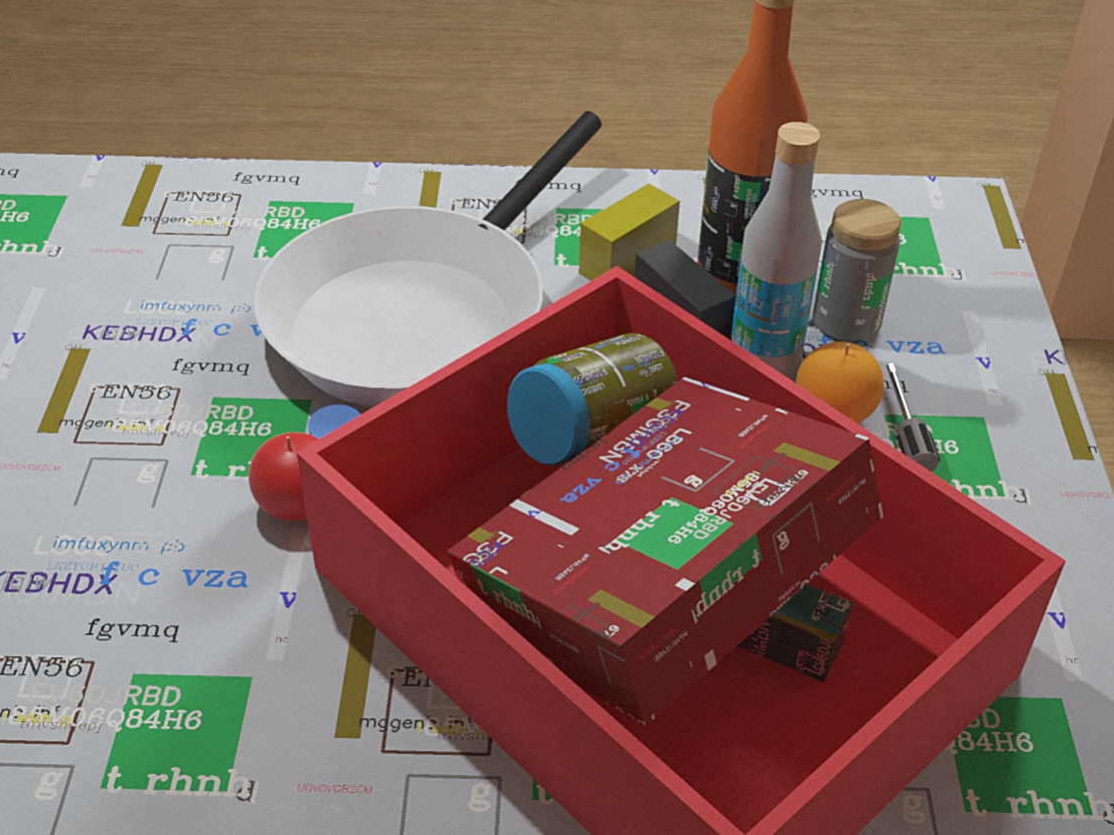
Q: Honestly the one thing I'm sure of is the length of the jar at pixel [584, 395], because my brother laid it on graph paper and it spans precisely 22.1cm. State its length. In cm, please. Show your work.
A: True size = 22.1 cm (from the question)
Answer: 22.1 cm
